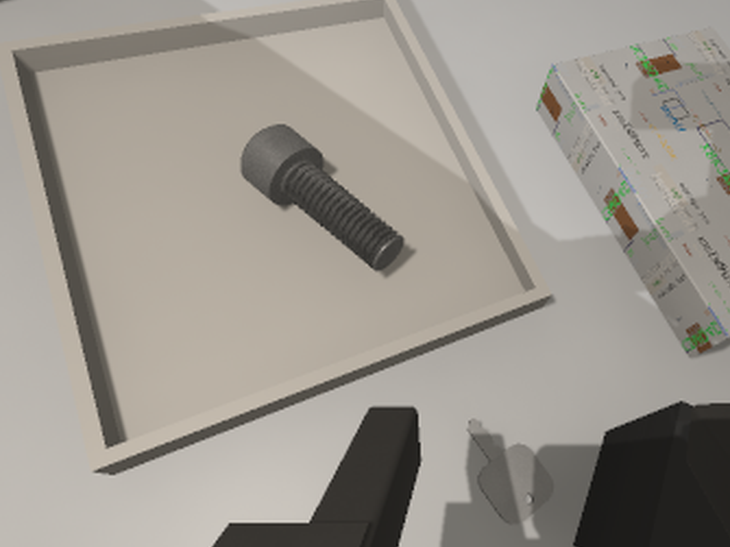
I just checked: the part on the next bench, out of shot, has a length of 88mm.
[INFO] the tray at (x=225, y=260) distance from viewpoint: 246mm.
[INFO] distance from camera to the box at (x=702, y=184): 220mm.
